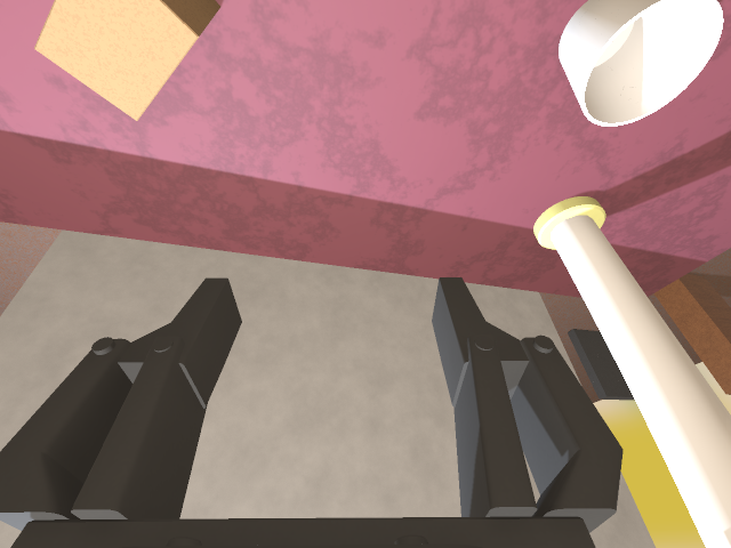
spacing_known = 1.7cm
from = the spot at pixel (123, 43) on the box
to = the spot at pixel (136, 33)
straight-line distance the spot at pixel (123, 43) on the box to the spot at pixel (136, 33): 1.7cm
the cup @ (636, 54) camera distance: 38.4cm
